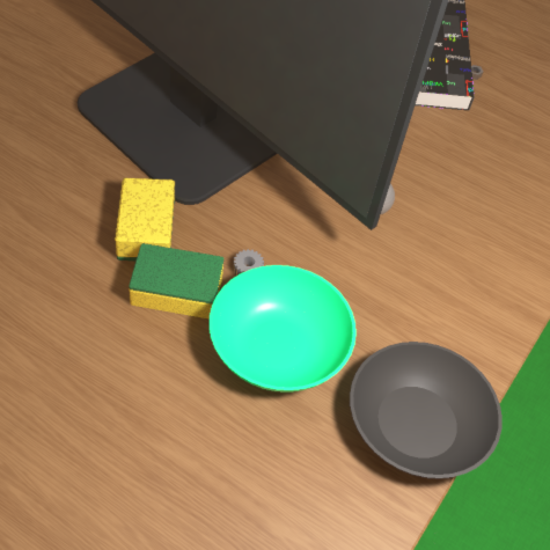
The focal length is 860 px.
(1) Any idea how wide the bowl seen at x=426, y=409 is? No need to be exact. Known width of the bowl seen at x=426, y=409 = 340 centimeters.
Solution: That 340 centimeters doesn't fit this picture. I'd estimate 13 centimeters.
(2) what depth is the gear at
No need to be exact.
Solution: about 90 centimeters
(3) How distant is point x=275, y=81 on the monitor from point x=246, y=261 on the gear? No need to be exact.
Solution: about 19 centimeters
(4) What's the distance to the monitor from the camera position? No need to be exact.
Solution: about 82 centimeters
